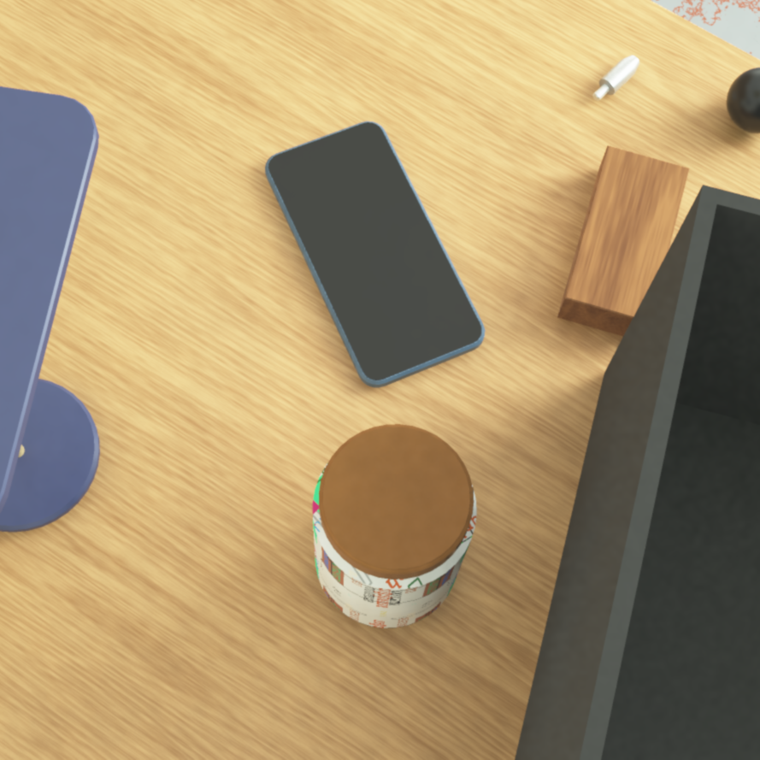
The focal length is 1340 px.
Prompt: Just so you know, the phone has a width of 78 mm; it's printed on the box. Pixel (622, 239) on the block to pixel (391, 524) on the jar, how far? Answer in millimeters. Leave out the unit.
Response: 255

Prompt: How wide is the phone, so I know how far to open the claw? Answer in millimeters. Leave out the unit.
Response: 78

